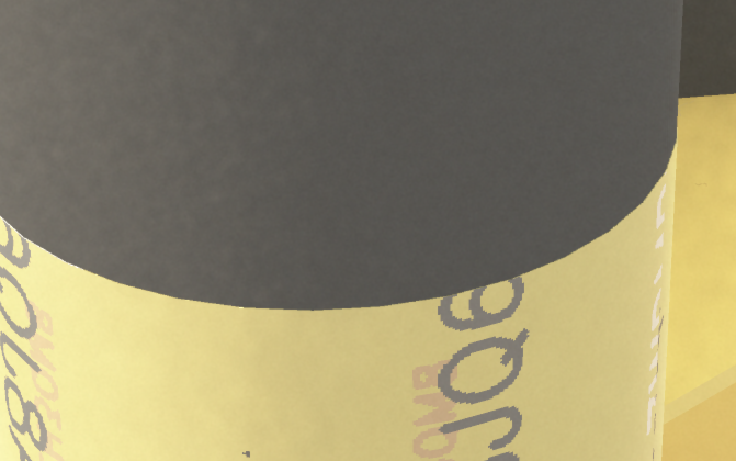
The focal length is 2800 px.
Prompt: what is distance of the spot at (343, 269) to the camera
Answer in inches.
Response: roughly 10 inches

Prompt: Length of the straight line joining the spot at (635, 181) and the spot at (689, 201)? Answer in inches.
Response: roughly 11 inches

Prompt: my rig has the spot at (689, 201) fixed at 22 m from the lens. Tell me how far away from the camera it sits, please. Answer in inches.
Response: About 22 inches, going by the photo. Is 22 m a typo?

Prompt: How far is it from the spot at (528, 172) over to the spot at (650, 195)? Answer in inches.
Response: roughly 1 inch

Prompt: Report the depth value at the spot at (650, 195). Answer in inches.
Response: roughly 11 inches

